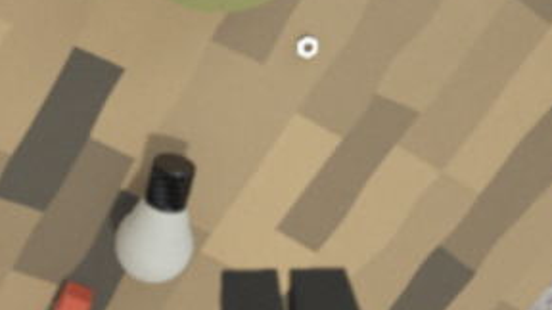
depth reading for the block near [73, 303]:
0.5 m
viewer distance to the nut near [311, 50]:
0.45 m
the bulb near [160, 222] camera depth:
0.45 m
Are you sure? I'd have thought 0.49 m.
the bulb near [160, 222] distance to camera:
0.45 m
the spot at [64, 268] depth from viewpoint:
0.5 m
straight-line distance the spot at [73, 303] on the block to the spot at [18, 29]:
0.17 m
